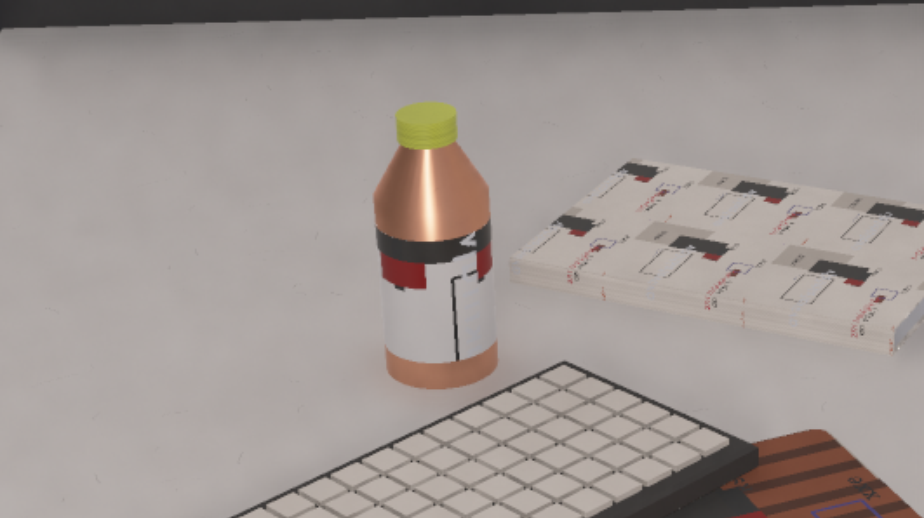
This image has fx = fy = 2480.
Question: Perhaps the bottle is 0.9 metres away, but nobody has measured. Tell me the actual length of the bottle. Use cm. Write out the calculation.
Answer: Depth ≈ 123.5 cm
Endpoints: (425, 102), (443, 389)
Span in the image = √((443 - 425)² + (389 - 102)²) = 288 px
Physical span = depth · span in the image / focal length = 123.5 · 288 / 2480 = 14.3 cm
